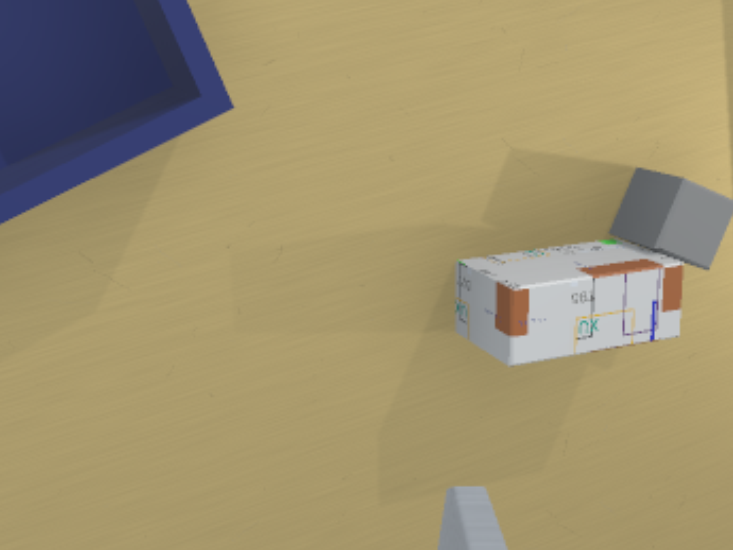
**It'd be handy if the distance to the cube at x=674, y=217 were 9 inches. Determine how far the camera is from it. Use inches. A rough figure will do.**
approximately 14 inches

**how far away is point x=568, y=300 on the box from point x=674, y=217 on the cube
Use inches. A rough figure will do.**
approximately 2 inches

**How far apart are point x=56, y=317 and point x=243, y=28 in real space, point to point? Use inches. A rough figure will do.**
approximately 4 inches

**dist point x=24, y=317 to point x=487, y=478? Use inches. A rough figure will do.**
approximately 7 inches

